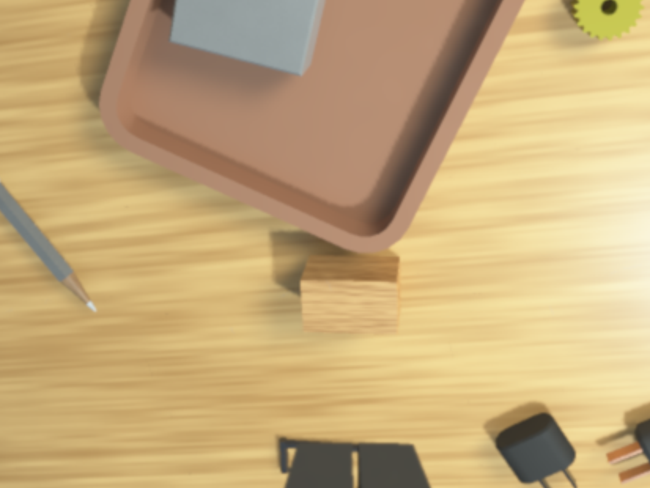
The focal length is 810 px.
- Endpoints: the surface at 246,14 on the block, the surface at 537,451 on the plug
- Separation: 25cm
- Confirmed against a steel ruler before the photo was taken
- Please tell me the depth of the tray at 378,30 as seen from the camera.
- Seen from the camera, the tray at 378,30 lies at a depth of 34.9cm.
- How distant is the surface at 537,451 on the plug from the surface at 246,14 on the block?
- The segment joining the surface at 246,14 on the block and the surface at 537,451 on the plug has a length of 25cm.
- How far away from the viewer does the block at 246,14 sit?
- The camera is separated from the block at 246,14 by 32.6cm.
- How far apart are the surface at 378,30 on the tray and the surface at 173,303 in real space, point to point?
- The distance from the surface at 378,30 on the tray to the surface at 173,303 is 17.5cm.
